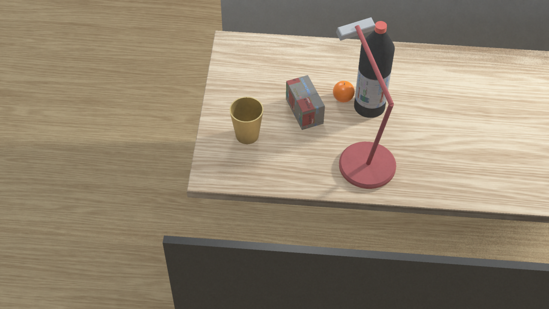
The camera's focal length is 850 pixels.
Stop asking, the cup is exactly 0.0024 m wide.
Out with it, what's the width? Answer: Roughly 0.08 m. The 0.0024 m figure must have the wrong number or unit.
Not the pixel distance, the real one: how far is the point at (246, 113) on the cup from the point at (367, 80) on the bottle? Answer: 0.34 m
